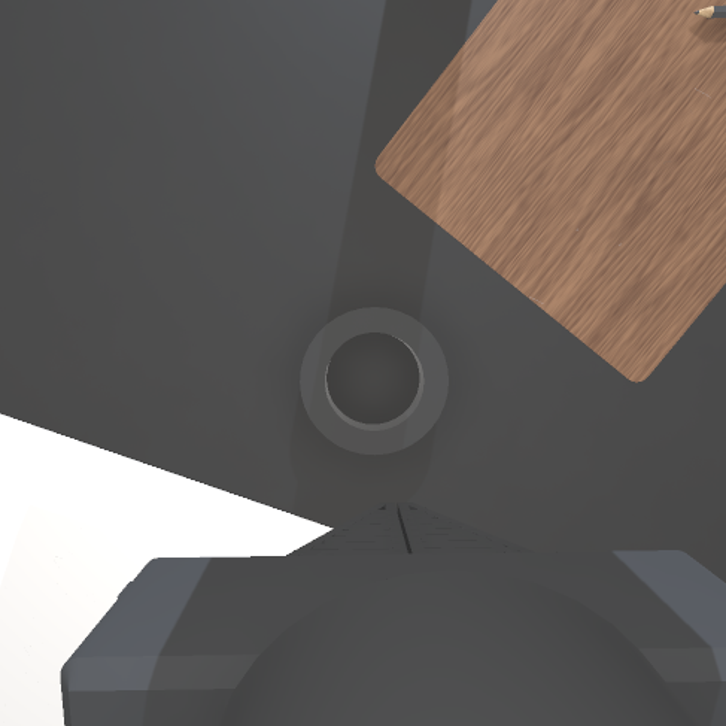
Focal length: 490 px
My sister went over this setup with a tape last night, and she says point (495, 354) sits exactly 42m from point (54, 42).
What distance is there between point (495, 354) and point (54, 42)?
Roughly 0.418m. The 42m figure must have the wrong number or unit.

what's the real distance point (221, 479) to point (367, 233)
Approx. 0.233m

